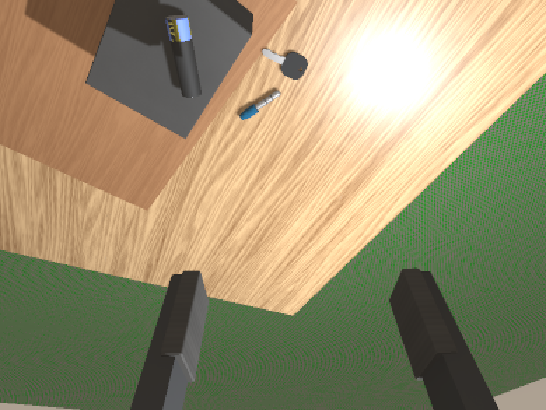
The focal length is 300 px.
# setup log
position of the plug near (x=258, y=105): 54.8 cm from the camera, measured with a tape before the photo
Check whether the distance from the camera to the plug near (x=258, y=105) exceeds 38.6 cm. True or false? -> true
